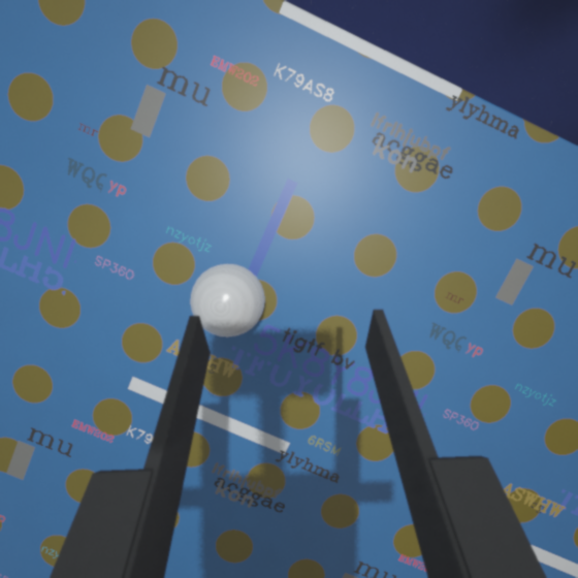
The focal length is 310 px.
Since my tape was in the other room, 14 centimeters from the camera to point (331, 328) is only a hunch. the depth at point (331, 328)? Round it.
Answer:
19 centimeters.
